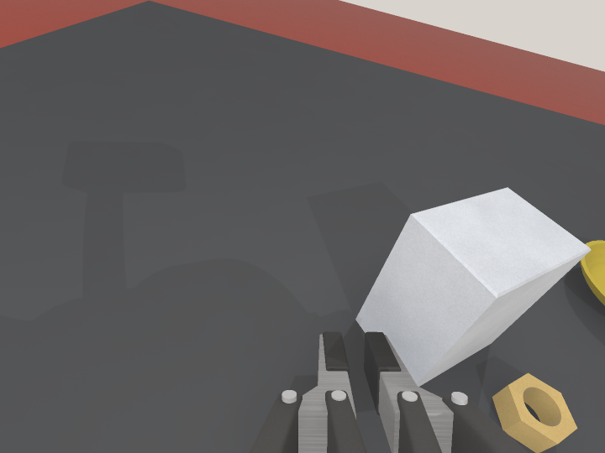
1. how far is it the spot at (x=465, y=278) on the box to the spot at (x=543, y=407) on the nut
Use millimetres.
95 mm
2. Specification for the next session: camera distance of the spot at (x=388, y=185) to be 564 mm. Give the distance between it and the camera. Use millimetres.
I'd estimate 286 mm.
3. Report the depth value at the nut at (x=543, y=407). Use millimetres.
The depth is 165 mm.
